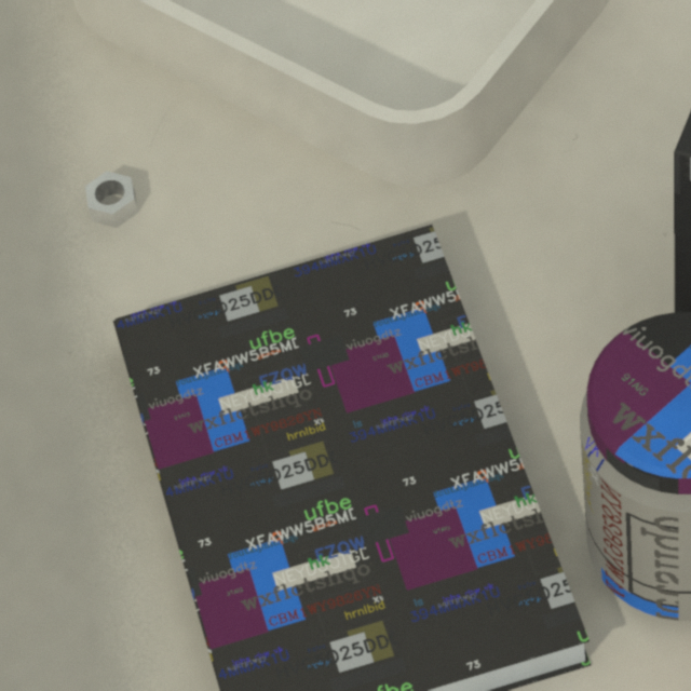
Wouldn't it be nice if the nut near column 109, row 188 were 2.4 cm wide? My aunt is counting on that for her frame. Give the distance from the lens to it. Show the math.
True span ≈ 2.0 cm
Edges: (87, 203), (135, 196)
Span in the image = √((135 - 87)² + (203 - 196)²) = 49 px
Focal length ≈ 2800 px
Depth = focal length × true span / span in the image = 2800 × 2.0 / 49 = 114.3 cm
